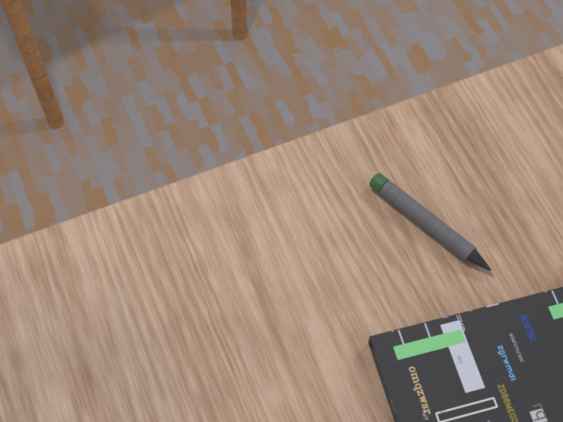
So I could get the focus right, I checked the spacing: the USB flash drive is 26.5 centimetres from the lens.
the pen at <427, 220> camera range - 54.1 centimetres.
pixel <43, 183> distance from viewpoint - 162.5 centimetres.
